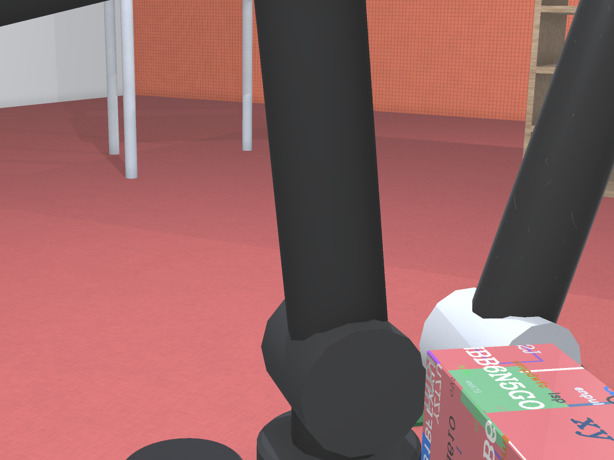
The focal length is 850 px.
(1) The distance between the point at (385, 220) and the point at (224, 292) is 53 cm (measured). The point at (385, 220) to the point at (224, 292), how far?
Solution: 53 cm
